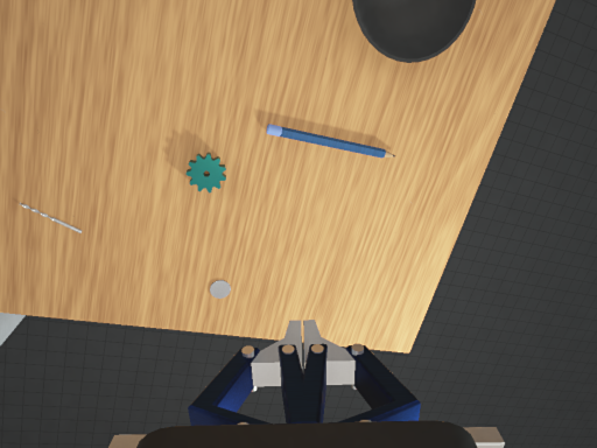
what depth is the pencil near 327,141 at 34.9 cm
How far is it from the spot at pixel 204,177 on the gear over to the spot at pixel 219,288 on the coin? 11.9 cm
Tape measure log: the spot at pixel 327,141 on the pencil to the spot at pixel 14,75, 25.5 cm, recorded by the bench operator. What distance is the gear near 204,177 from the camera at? 33.3 cm
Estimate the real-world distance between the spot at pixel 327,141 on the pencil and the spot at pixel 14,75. 25.5 cm
